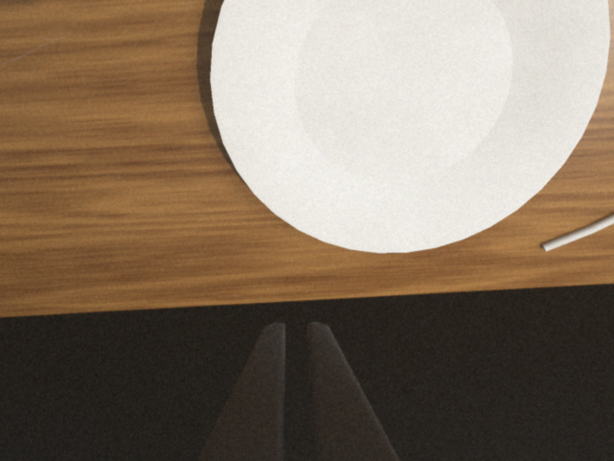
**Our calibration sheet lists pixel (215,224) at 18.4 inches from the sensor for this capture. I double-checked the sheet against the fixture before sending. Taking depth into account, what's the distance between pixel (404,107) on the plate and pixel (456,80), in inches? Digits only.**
1.7

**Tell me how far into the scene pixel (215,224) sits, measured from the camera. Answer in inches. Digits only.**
18.4

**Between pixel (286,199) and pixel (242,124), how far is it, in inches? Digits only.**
2.9

